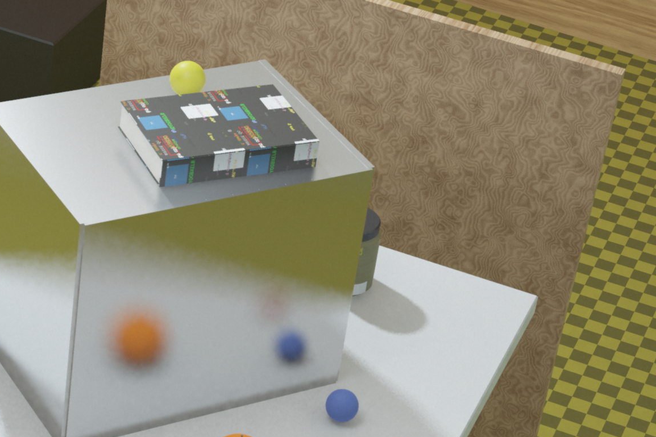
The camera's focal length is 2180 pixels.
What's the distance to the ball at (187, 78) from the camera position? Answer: 8.4 feet
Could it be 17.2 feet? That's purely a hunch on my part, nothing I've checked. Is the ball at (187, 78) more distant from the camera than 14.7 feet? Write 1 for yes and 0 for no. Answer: 0
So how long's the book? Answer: 0.7 feet
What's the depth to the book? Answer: 8 feet
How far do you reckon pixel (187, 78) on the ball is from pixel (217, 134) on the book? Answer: 0.4 feet
